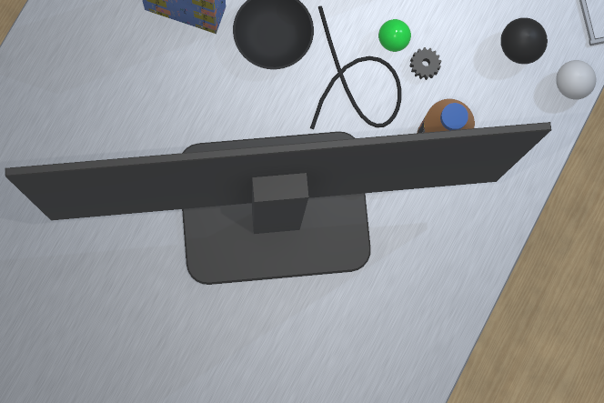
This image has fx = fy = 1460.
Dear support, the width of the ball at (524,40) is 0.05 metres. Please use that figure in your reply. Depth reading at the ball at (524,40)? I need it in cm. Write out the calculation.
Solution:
True span ≈ 5.0 cm, as given
Edges: (502, 48), (545, 33)
Span in the image = √((545 - 502)² + (48 - 33)²) = 46 px
Depth = focal length · true span / span in the image = 1460 · 5.0 / 46 = 158.7 cm
